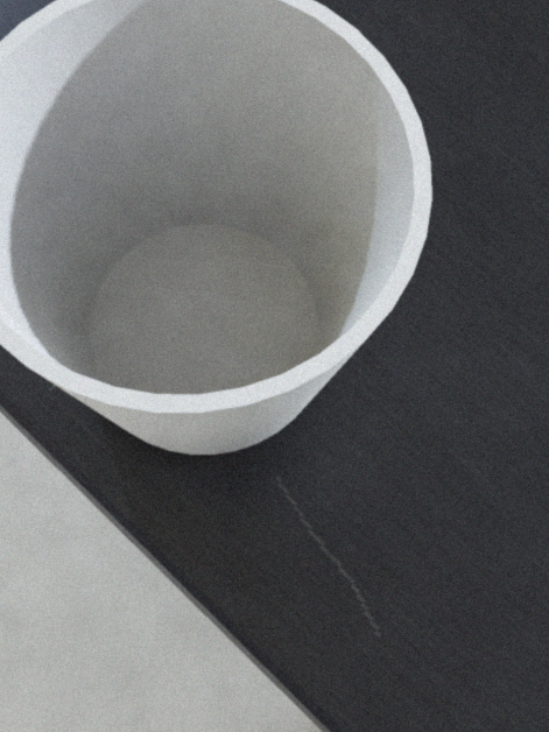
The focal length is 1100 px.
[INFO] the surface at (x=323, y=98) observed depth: 21 centimetres
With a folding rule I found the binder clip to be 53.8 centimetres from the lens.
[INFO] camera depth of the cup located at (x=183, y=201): 25.3 centimetres
